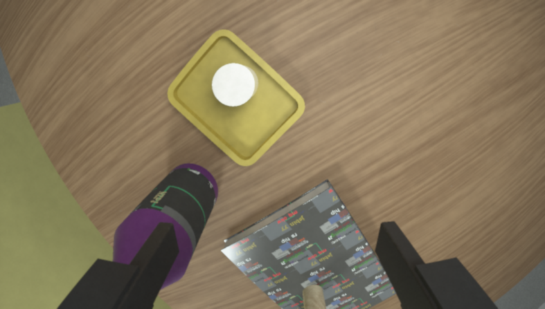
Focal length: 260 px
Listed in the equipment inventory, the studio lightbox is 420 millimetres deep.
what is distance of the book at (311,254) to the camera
approx. 281 millimetres
